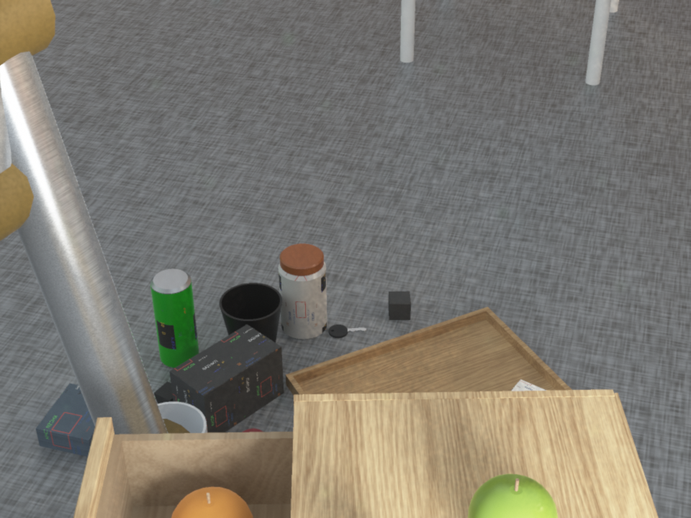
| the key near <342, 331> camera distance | 155 centimetres. |
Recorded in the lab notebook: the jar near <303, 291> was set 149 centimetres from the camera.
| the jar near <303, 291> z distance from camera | 149 centimetres. |
